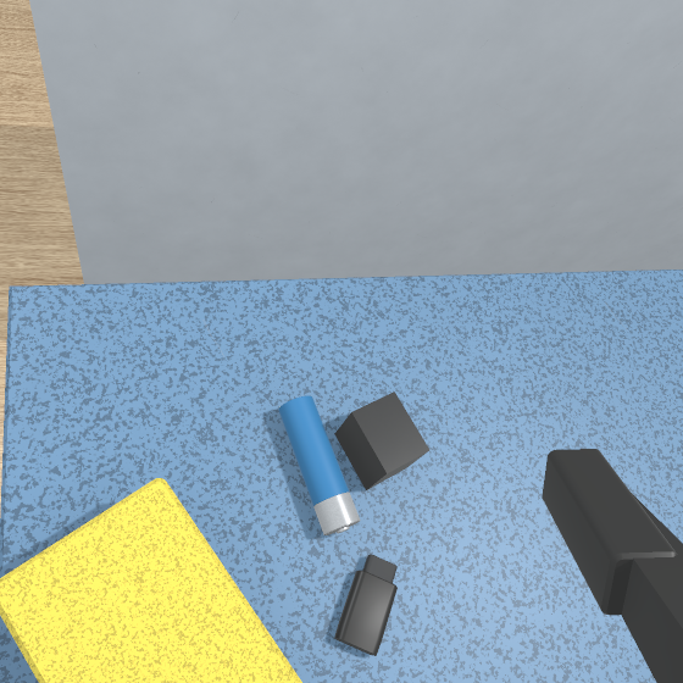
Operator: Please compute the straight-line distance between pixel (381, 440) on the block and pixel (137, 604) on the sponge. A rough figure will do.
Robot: I'd say 0.12 m.
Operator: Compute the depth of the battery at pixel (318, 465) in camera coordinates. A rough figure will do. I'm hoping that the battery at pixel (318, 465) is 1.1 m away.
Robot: Its depth is about 0.29 m.
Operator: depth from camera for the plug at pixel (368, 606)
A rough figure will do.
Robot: The depth is 0.27 m.
